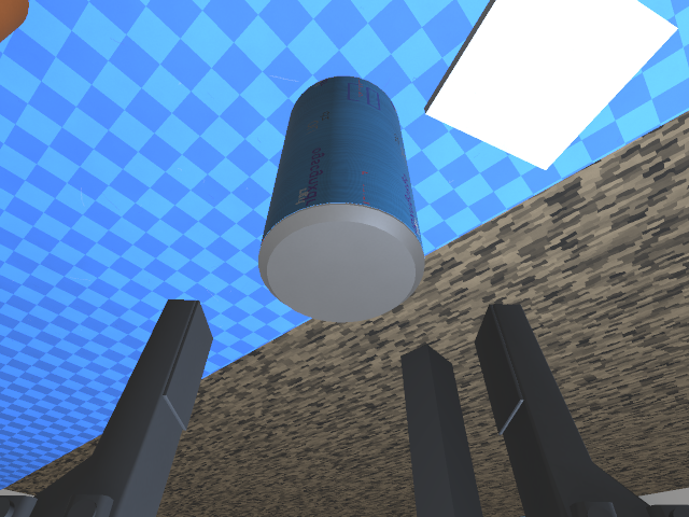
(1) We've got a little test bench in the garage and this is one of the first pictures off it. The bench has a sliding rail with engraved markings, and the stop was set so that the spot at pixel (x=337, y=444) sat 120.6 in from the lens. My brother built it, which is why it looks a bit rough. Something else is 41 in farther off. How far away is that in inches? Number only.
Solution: 161.6
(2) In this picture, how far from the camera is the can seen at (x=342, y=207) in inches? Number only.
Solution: 6.4
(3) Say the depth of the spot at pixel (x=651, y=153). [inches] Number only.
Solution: 52
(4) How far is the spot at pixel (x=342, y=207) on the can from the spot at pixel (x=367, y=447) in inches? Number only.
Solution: 129.5
